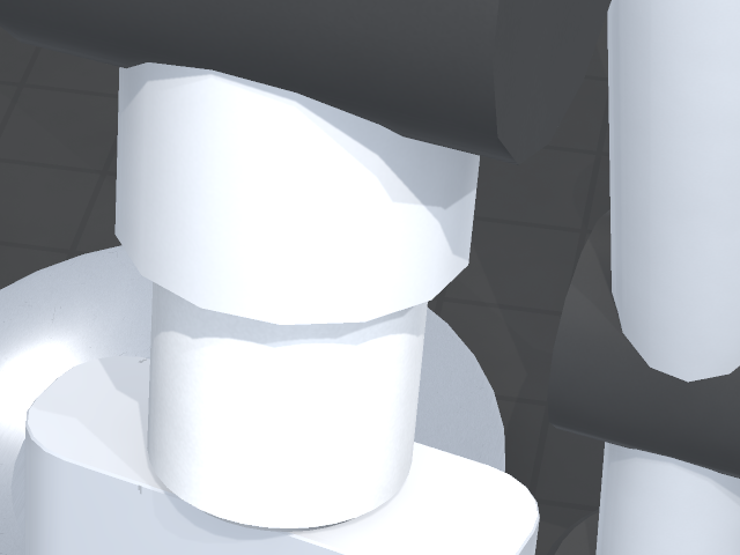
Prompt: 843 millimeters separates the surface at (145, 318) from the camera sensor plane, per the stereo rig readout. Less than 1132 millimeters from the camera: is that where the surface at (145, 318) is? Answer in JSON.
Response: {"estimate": true}

